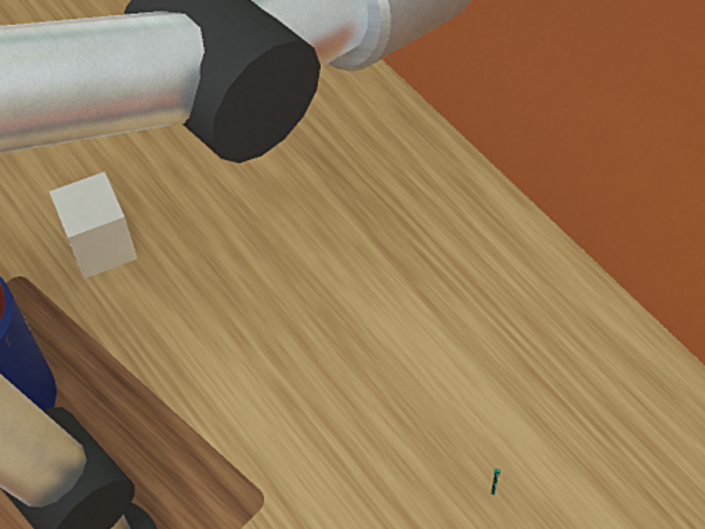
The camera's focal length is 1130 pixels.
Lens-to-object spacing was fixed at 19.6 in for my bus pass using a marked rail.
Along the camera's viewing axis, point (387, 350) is 33.9 in out.
